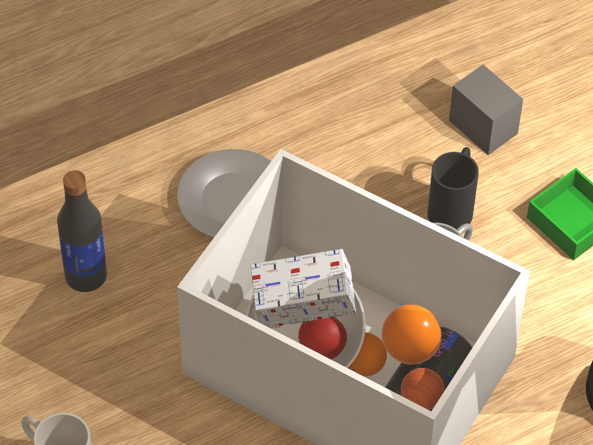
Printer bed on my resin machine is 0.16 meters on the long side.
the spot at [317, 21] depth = 4.33 meters
